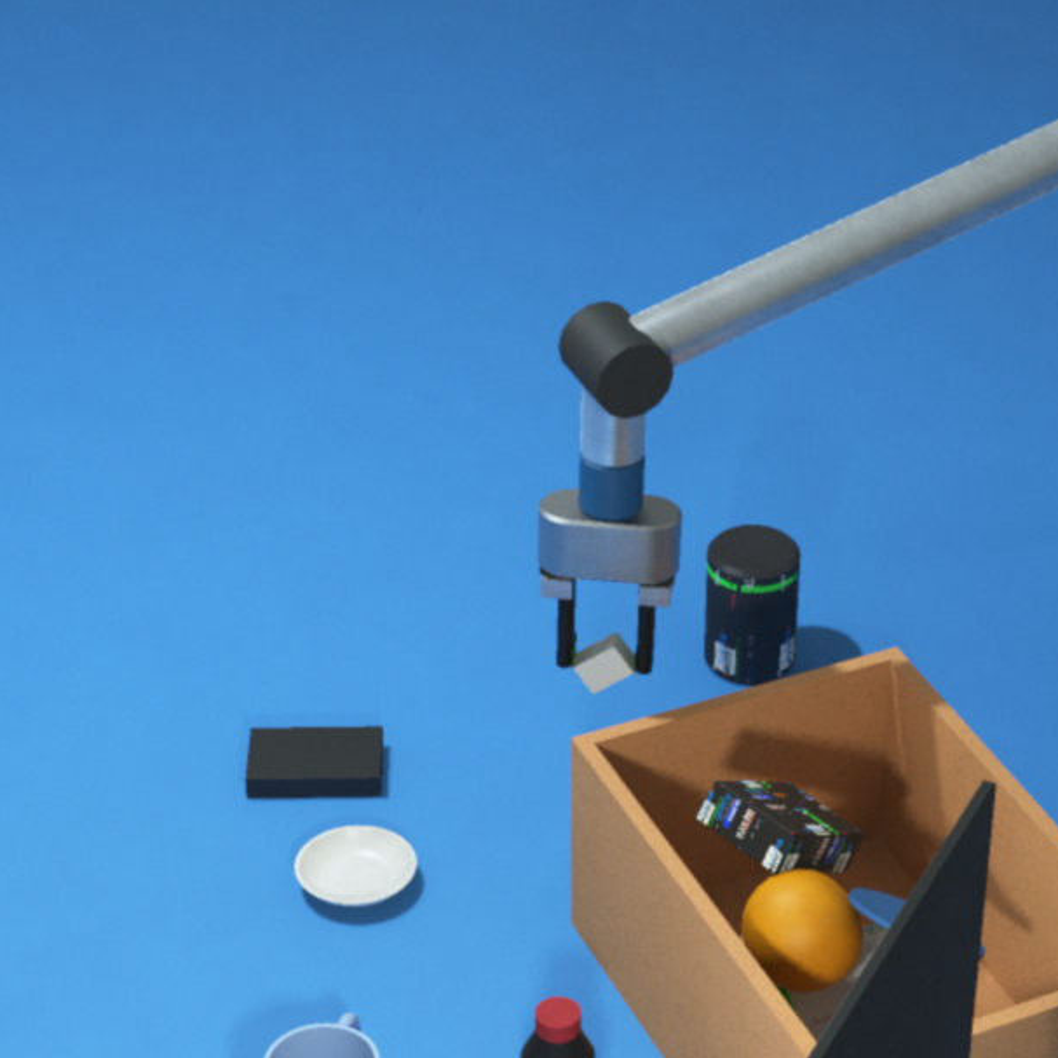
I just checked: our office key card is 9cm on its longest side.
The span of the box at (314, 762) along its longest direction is 10cm.
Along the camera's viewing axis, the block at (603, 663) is 229cm out.
